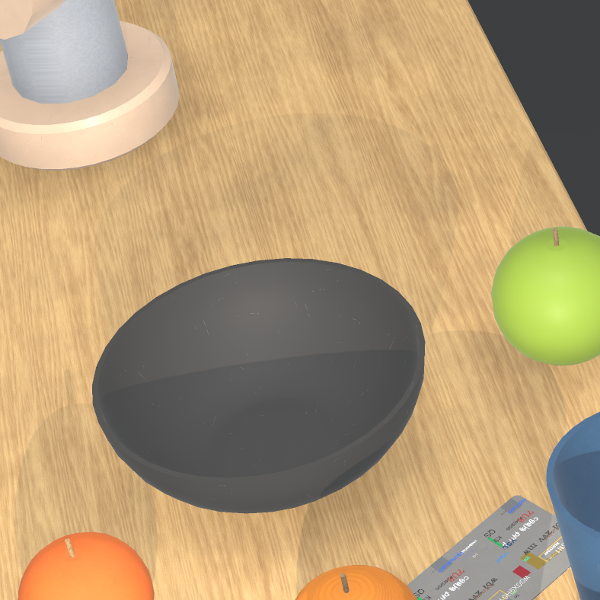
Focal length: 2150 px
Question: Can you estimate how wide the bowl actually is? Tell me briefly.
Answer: Approximately 168 mm.

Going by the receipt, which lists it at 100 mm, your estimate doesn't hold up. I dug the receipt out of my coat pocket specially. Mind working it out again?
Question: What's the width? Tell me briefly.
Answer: Based on your figure, 100 mm.

